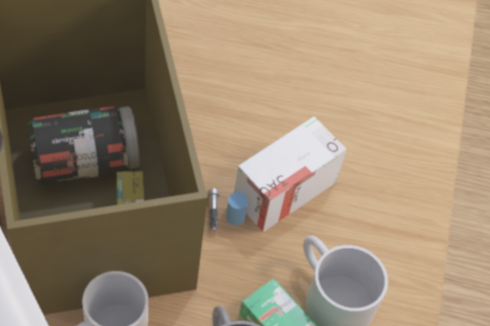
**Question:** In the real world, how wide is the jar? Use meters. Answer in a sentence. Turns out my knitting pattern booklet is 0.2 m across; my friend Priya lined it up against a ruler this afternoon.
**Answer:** The physical width of the jar comes out to 0.08 m.

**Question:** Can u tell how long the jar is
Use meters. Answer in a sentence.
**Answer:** Along its longest axis, the jar measures 0.13 m.

